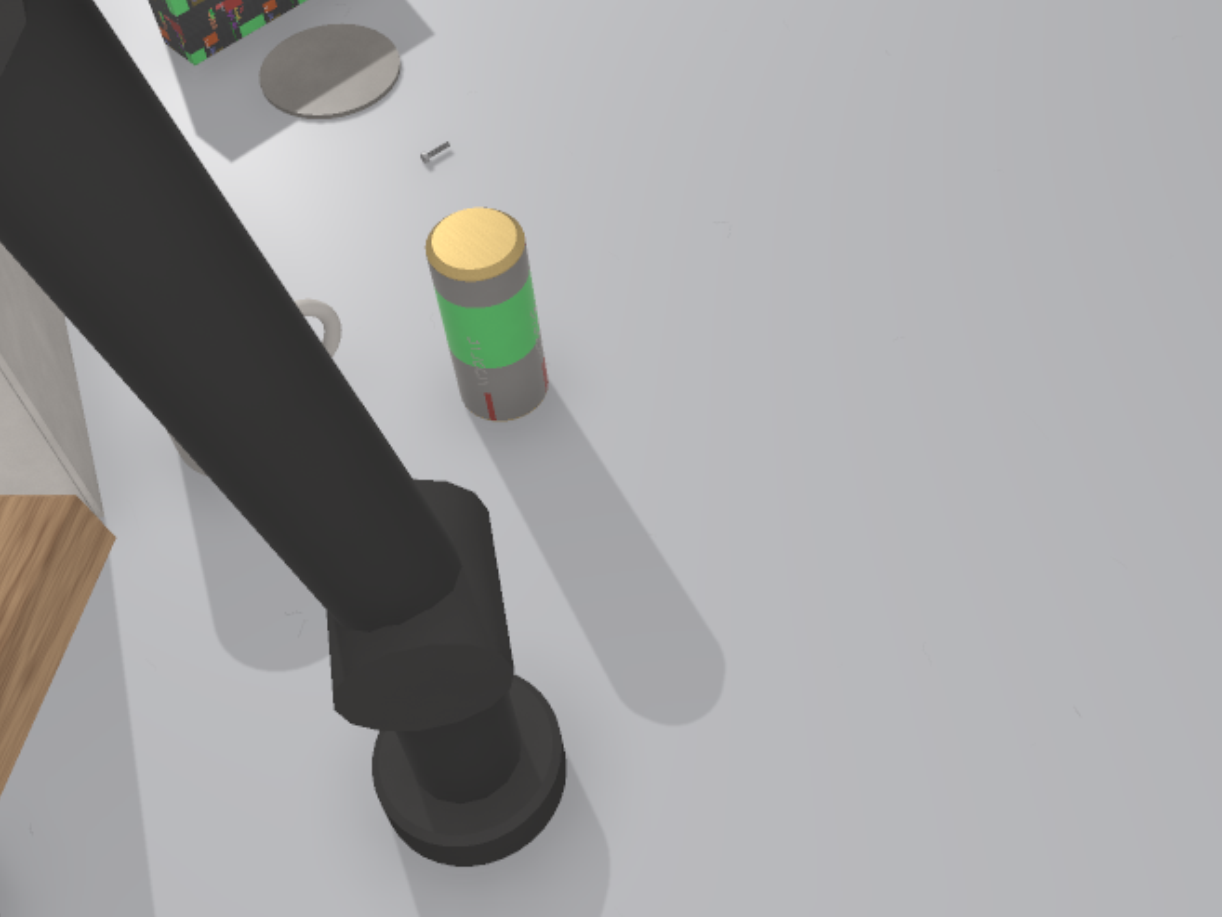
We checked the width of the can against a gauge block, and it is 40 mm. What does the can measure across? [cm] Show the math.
Physical span = 4.0 cm (your figure)
There's nothing to calculate: the width is 4.0 cm.
